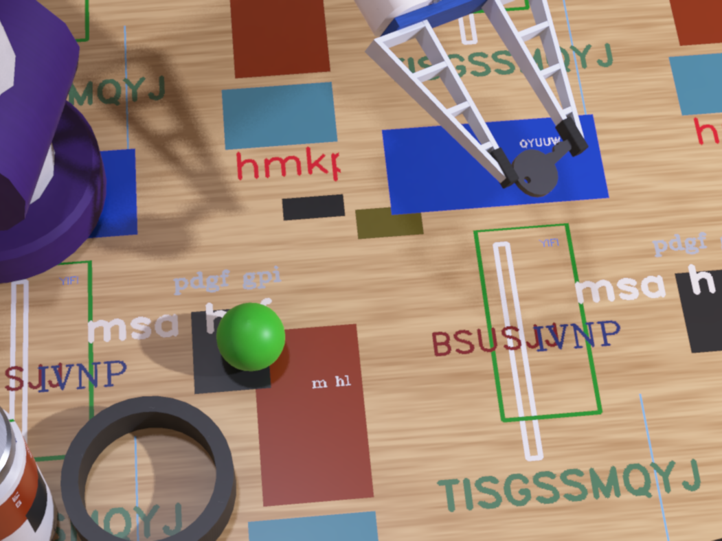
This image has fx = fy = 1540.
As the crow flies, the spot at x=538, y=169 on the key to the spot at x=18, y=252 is 313 mm.
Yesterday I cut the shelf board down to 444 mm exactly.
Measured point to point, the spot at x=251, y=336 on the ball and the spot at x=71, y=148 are 171 mm apart.
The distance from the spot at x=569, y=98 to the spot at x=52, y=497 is 358 mm.
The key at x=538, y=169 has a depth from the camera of 807 mm.
